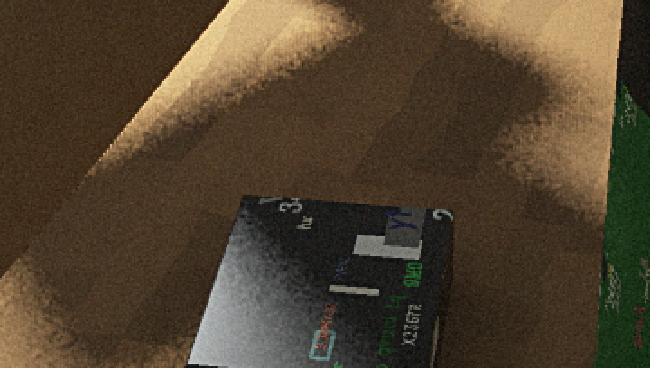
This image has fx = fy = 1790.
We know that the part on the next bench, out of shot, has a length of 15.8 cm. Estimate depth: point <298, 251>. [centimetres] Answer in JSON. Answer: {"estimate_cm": 55.5}
